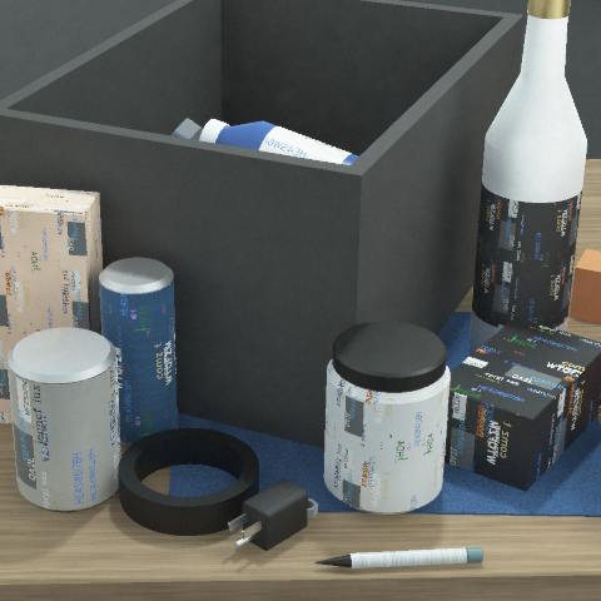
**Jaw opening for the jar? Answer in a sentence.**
That'd be about 8 cm.

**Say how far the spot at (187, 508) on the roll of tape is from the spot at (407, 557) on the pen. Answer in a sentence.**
It comes to 14.8 cm.

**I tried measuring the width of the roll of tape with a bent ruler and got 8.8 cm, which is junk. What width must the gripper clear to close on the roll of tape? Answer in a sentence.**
I'd put it at 9.5 cm.

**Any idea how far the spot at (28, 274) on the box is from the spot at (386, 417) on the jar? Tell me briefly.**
roughly 27.9 cm

